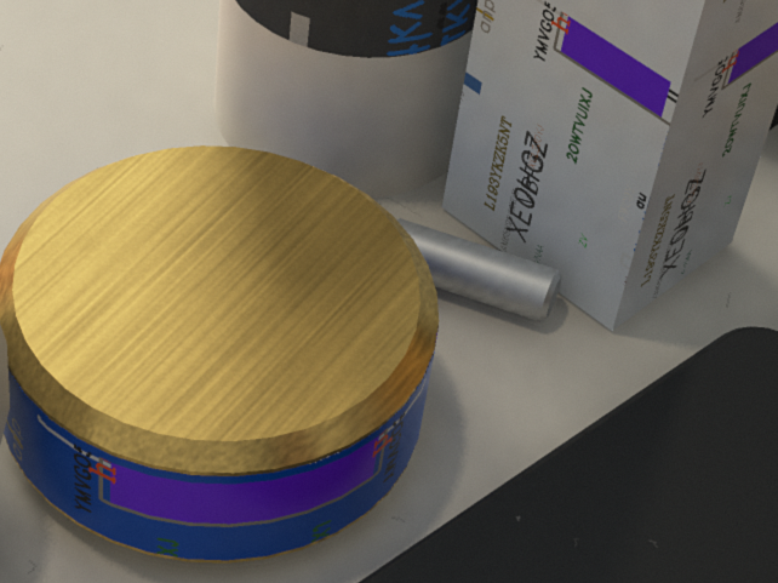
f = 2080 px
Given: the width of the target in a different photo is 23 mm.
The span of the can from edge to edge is 80 mm.
